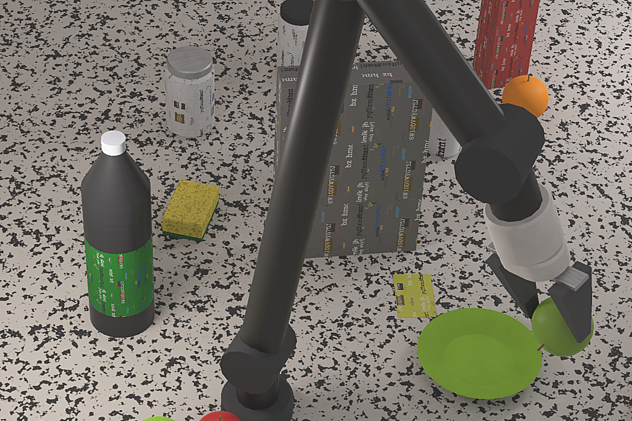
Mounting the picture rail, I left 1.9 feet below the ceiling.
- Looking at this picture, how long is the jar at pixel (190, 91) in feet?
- 0.5 feet.
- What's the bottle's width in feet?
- 0.3 feet.
